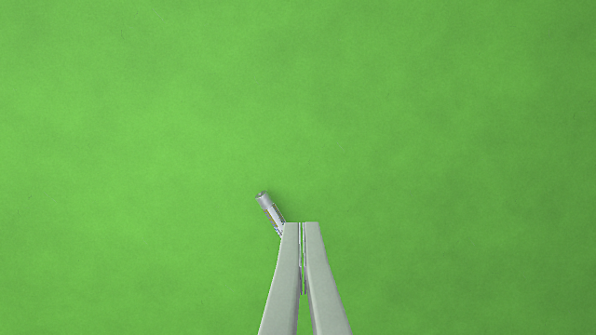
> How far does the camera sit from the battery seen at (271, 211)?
about 26.8 centimetres
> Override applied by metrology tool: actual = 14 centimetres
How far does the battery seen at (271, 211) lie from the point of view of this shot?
14 centimetres
